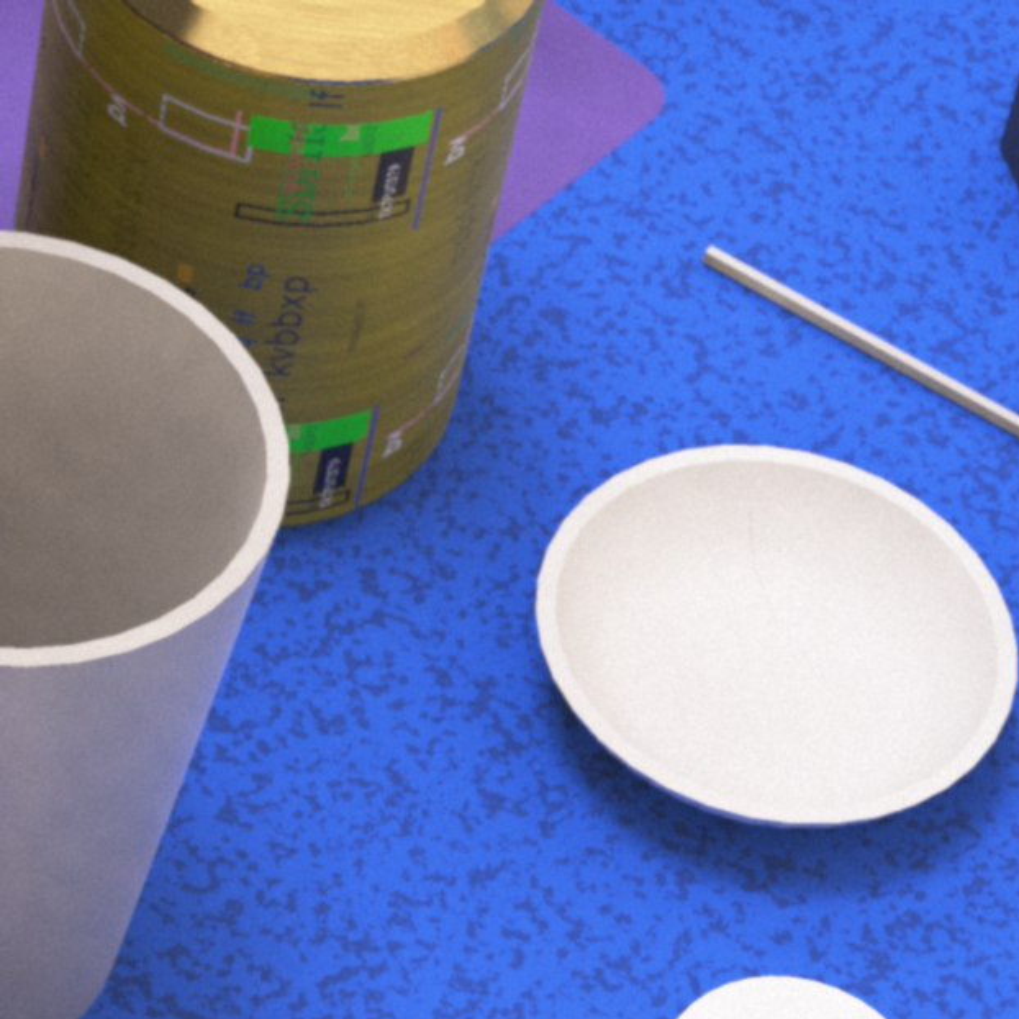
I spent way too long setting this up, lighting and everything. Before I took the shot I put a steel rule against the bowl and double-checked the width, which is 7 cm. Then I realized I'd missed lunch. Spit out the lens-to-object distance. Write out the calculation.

Real size = 7.0 cm, as given
Endpoints: (541, 570), (1010, 704)
Size in pixels = √((1010 − 541)² + (704 − 570)²) = 488 px
Focal length ≈ 6290 px
Depth = focal length × real size / size in pixels = 6290 × 7.0 / 488 = 90.2 cm
